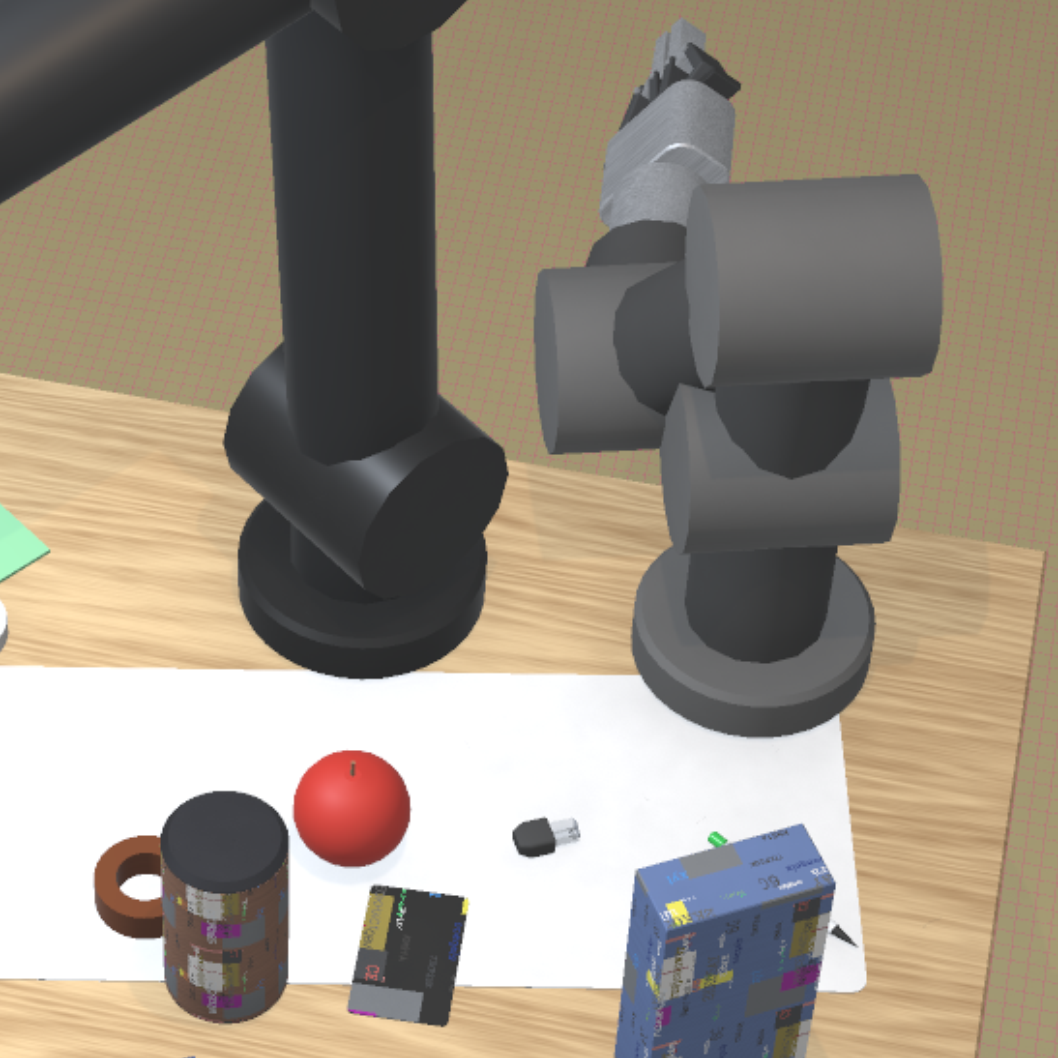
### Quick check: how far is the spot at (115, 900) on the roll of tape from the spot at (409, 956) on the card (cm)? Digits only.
16

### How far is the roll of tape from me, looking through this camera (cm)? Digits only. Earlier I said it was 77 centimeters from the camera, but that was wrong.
209

